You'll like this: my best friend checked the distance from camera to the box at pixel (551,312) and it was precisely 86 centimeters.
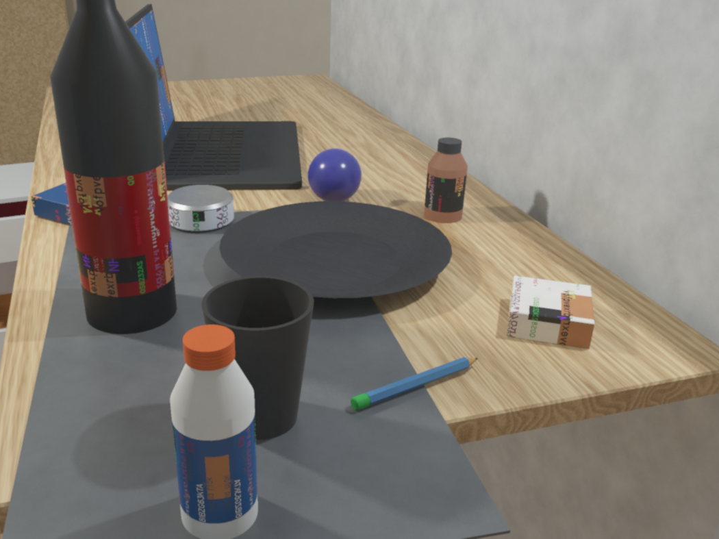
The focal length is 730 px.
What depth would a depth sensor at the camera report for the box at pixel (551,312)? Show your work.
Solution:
Depth = 86.0 cm, as given
So the depth is 86.0 cm.
